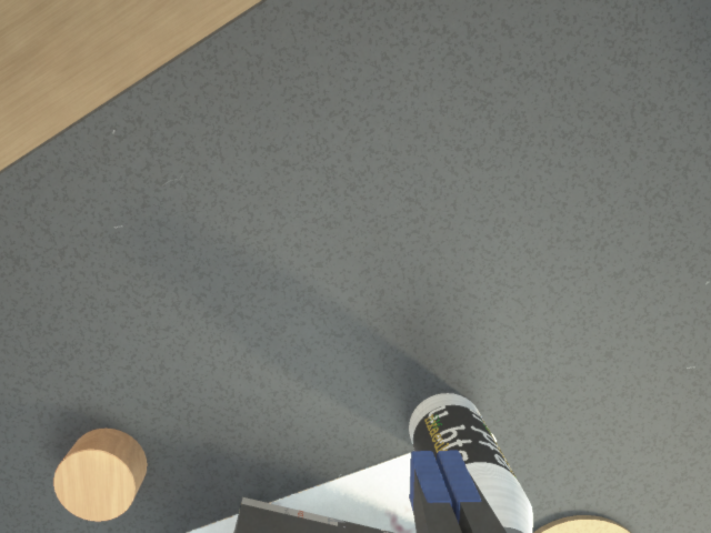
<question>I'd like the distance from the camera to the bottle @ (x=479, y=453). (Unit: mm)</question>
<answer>Around 287 millimetres.</answer>
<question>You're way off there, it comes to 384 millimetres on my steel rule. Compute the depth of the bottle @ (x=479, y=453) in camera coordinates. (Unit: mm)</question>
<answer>It's 384 millimetres away.</answer>
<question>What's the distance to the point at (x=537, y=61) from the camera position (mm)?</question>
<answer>It's 416 millimetres away.</answer>
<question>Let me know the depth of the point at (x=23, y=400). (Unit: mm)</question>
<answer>The camera is 450 millimetres from the point at (x=23, y=400).</answer>
